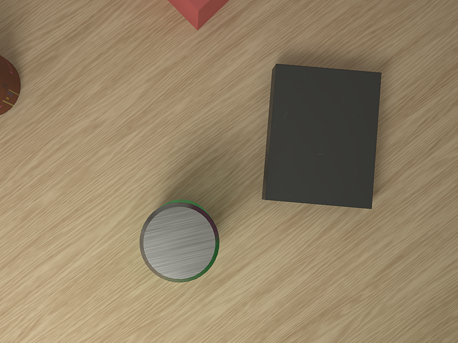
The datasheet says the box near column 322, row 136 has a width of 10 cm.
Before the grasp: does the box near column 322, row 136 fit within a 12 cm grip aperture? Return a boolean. true
